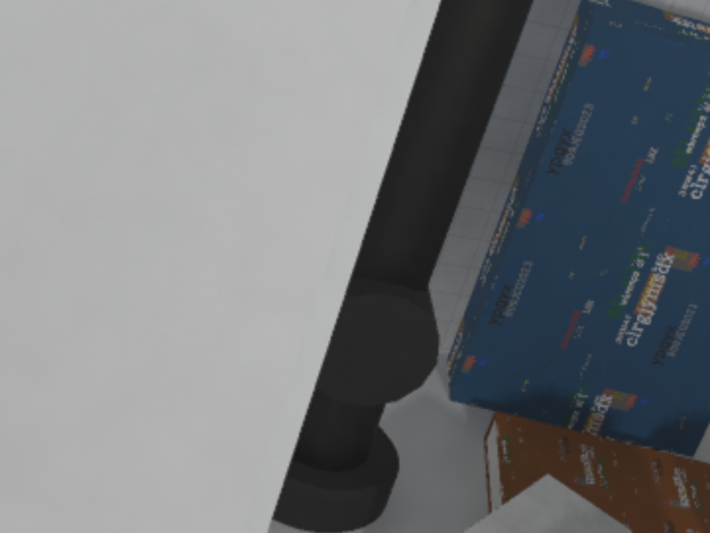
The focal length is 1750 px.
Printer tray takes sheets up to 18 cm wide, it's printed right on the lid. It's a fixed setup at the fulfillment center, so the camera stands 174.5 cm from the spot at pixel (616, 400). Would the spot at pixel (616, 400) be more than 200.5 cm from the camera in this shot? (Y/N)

N

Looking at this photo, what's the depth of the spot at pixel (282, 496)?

149.3 cm

